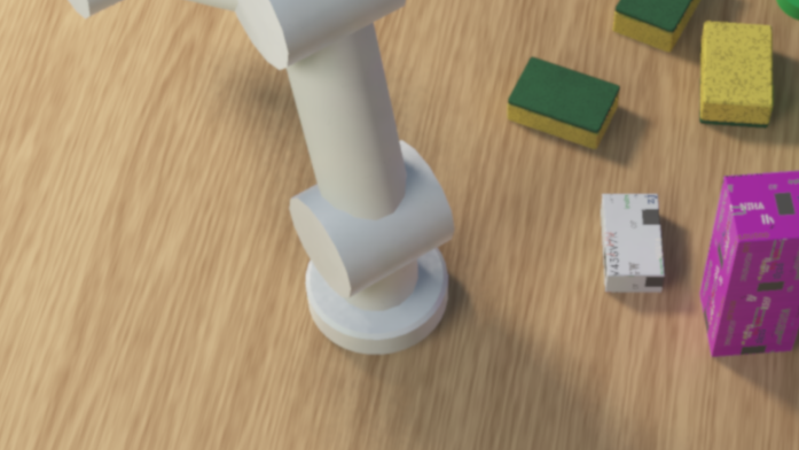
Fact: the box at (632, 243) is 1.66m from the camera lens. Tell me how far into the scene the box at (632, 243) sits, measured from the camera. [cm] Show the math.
Distance ≈ 166.0 cm (your figure)
No estimate is needed, so the answer is 166.0 cm.
